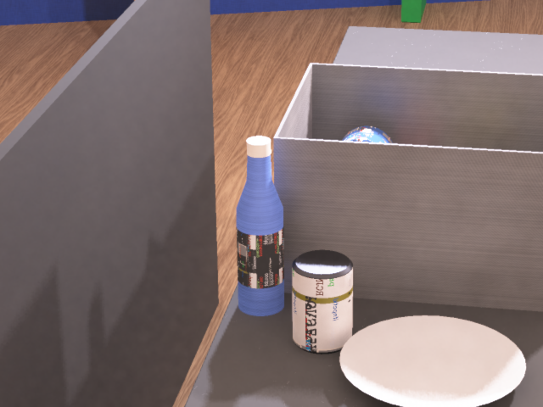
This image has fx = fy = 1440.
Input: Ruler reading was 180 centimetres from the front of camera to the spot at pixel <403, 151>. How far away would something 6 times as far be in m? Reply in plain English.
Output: That comes to 10.8 meters.
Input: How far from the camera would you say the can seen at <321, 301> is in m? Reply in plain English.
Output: Seen from the camera, the can seen at <321, 301> lies at a depth of 1.73 meters.
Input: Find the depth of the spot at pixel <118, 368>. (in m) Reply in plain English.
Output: The camera sees the spot at pixel <118, 368> at a depth of 2.5 meters.
